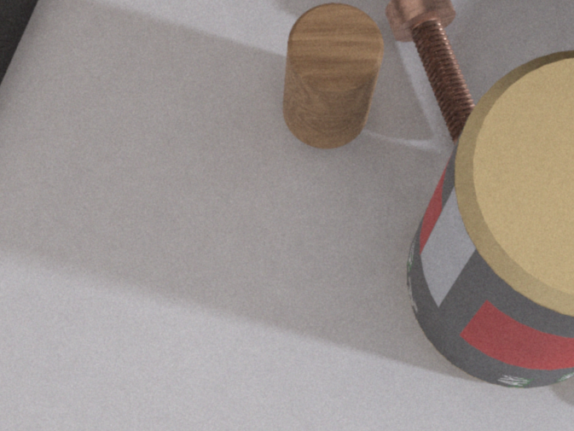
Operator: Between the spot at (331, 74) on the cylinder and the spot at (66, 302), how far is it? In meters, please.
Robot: 0.118
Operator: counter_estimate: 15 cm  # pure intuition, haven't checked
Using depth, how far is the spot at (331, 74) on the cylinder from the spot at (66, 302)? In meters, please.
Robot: 0.118
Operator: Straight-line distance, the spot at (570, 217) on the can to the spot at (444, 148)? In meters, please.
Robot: 0.126
